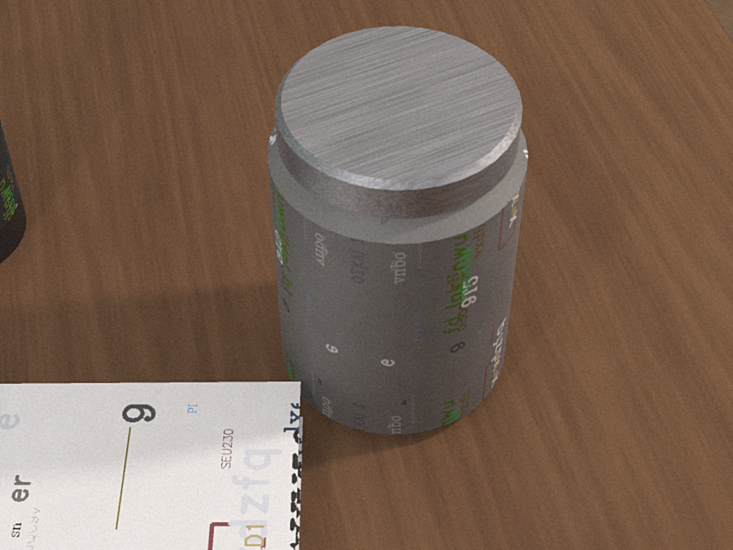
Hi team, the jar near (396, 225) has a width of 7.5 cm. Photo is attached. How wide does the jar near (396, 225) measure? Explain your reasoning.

Real span = 7.5 cm (your figure)
Answer: 7.5 cm
